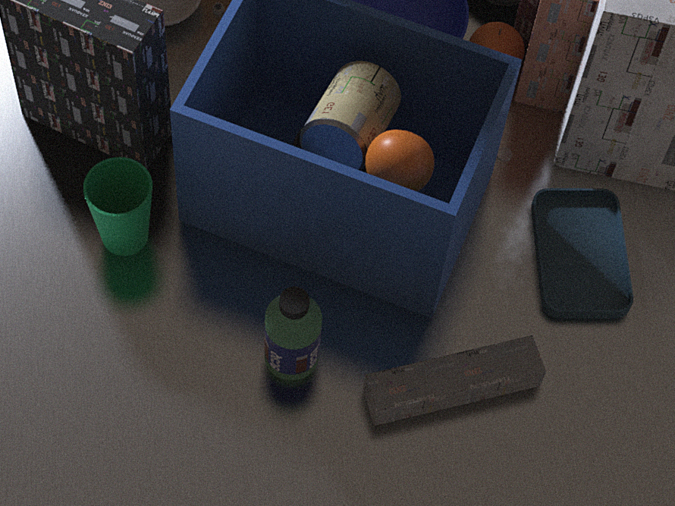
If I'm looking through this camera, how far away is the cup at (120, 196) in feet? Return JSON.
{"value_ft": 5.3}
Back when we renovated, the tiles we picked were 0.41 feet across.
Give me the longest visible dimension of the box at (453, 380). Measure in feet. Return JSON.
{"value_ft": 0.6}
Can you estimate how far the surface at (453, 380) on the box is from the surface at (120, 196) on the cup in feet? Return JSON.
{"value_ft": 1.4}
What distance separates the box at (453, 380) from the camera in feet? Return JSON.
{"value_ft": 5}
